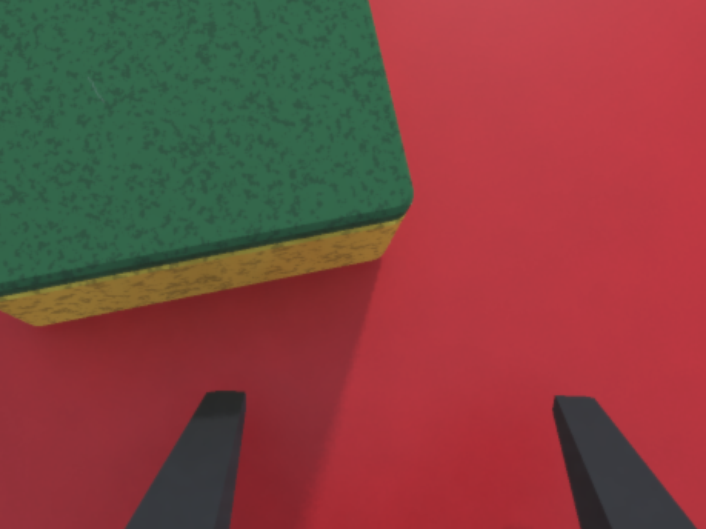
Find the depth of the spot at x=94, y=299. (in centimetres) 14.7
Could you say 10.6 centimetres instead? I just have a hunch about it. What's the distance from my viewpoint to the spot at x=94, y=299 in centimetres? 14.7
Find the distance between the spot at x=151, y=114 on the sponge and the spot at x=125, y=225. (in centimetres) 1.9
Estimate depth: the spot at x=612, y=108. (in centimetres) 18.2
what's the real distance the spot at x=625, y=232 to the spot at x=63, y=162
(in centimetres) 11.3
